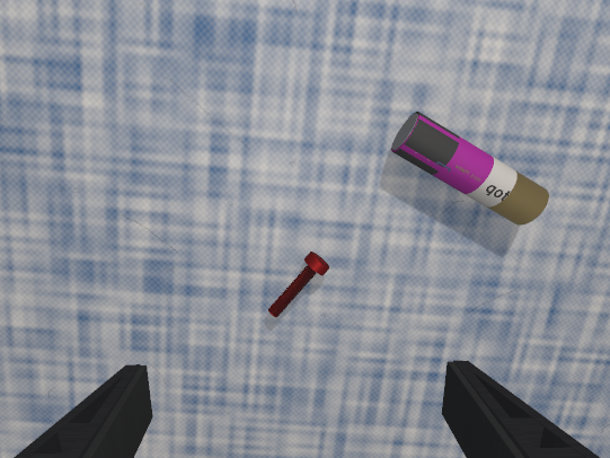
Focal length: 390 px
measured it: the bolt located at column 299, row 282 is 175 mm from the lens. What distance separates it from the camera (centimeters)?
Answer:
17.5 centimetres
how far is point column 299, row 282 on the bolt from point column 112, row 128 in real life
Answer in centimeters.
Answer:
10.4 centimetres
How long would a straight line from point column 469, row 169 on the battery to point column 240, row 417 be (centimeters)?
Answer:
16 centimetres
